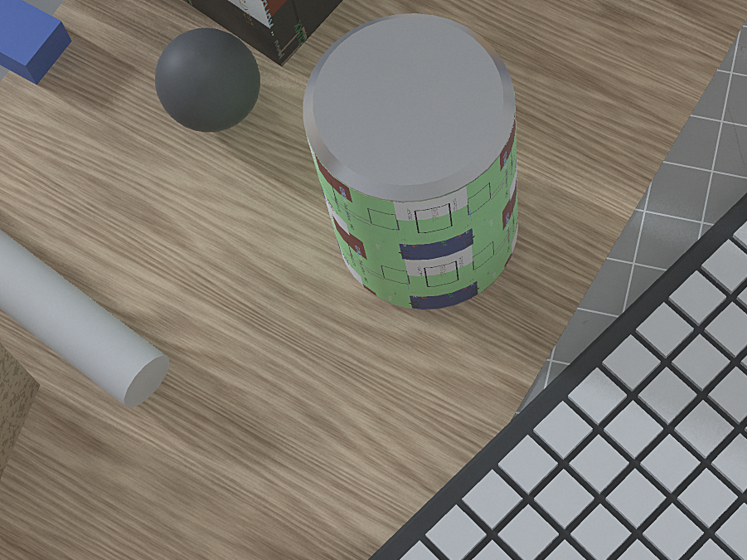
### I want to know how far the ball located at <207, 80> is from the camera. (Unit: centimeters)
61 cm

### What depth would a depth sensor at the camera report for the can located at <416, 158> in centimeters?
52 cm

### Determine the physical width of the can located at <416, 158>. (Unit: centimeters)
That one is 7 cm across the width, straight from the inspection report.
7 cm

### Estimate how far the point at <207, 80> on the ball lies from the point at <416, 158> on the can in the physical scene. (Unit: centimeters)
13 cm

